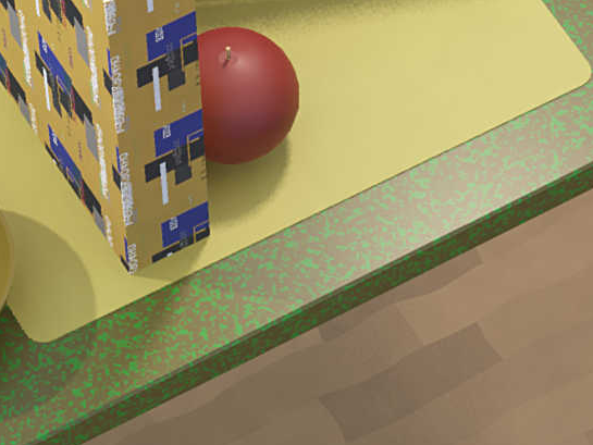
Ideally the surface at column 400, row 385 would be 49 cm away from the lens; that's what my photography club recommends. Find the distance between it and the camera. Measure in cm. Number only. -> 366
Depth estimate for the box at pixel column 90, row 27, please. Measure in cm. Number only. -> 269
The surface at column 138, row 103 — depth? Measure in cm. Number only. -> 273
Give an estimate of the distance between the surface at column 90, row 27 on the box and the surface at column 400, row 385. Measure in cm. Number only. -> 102
